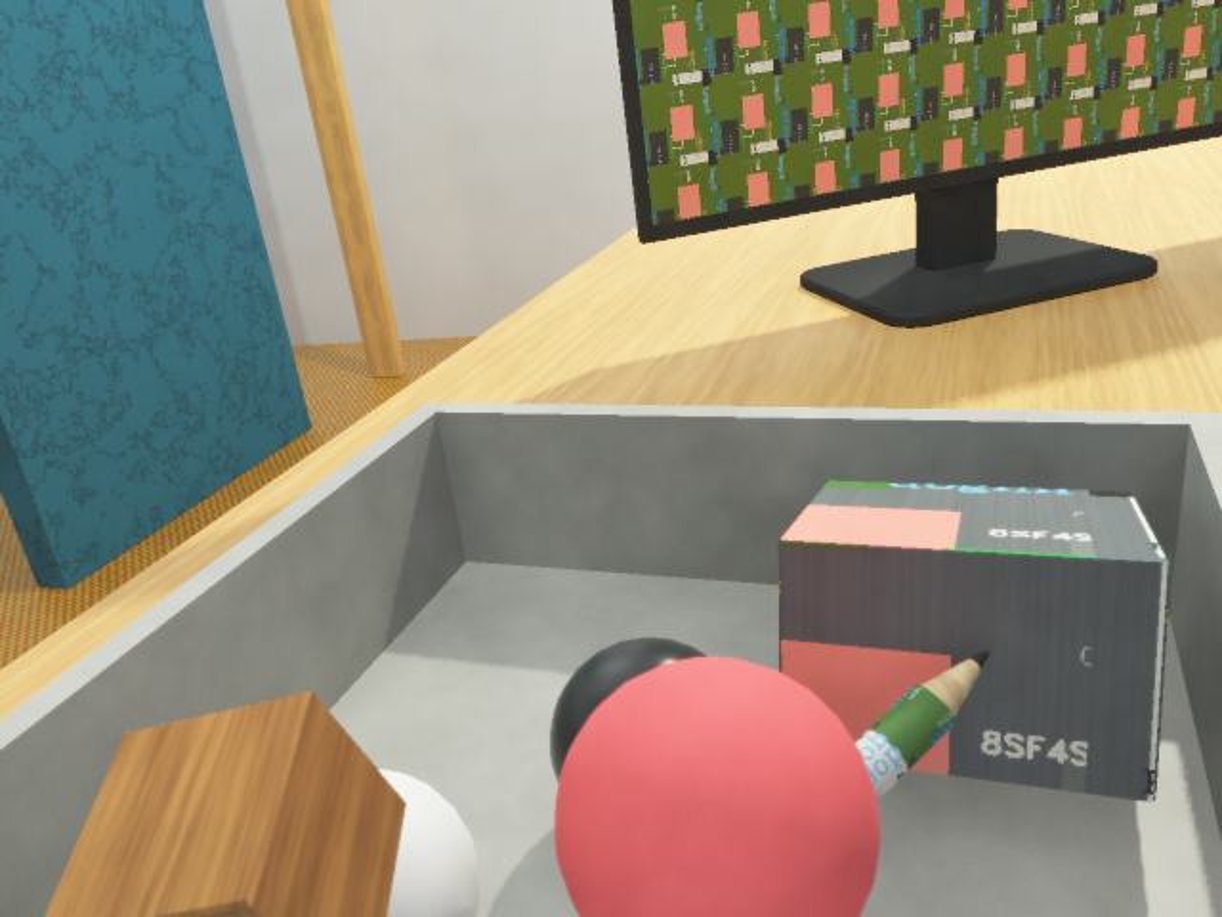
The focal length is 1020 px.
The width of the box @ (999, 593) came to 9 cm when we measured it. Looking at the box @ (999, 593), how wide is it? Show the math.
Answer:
Physical span = 9.0 cm, as given
So the width is 9.0 cm.
